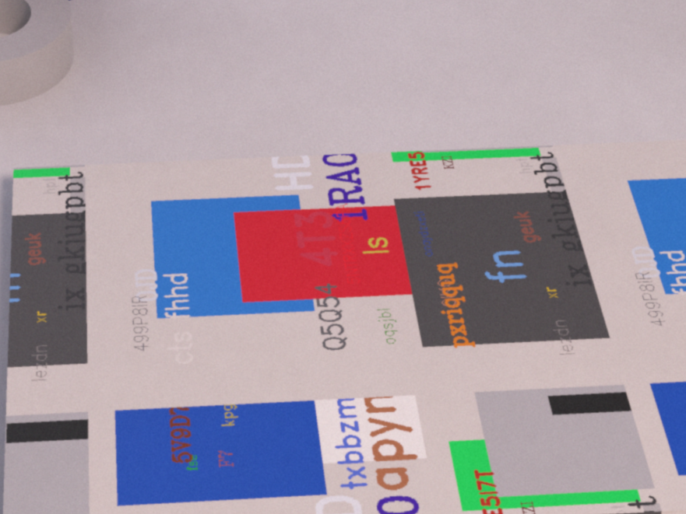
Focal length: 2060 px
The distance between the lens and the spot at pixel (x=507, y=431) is 58.7cm.
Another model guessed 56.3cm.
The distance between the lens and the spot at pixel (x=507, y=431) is 58.7cm.
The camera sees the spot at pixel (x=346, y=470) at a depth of 57.3cm.
